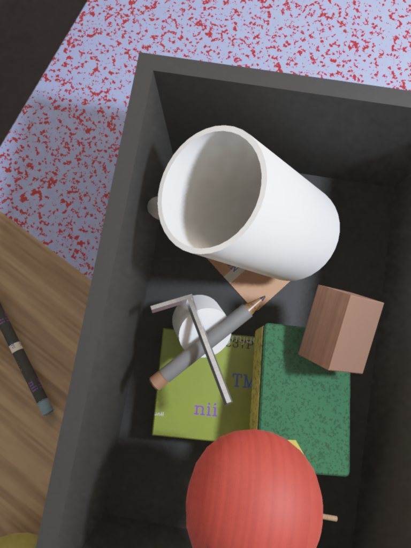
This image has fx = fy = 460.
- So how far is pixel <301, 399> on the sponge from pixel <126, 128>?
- About 19.2 cm.
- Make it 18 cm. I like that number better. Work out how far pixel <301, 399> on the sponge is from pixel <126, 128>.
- About 19.2 cm.
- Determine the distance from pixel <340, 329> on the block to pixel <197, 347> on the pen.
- About 8.8 cm.
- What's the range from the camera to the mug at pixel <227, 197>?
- About 31.4 cm.
